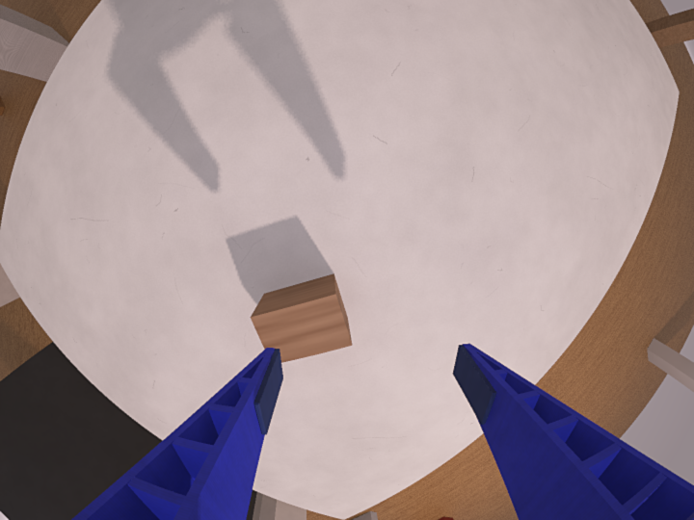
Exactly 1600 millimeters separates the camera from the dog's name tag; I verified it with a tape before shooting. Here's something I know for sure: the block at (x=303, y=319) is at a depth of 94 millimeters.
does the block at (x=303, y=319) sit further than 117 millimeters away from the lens No
